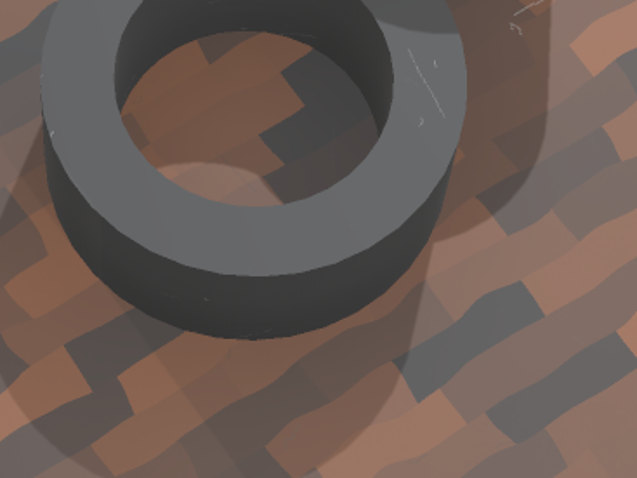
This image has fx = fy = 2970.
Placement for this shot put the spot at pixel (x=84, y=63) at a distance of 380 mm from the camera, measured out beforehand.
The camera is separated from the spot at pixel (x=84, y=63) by 380 mm.
